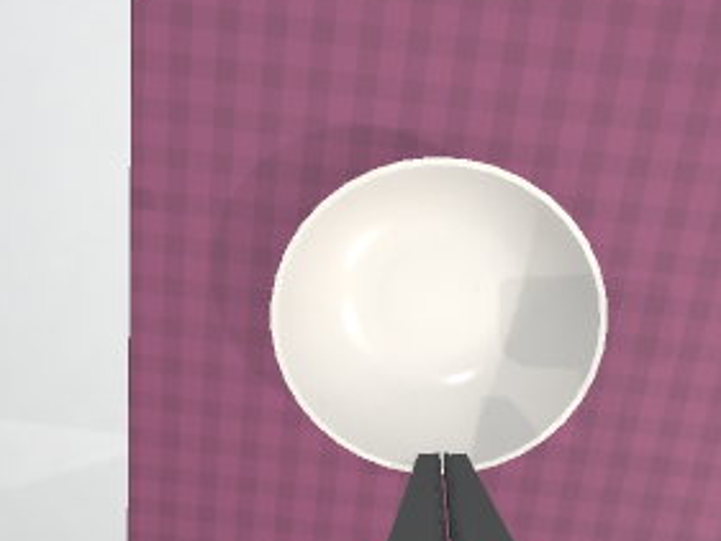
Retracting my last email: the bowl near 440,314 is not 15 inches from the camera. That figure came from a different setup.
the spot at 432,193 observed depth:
10.5 inches
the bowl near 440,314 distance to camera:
11.5 inches
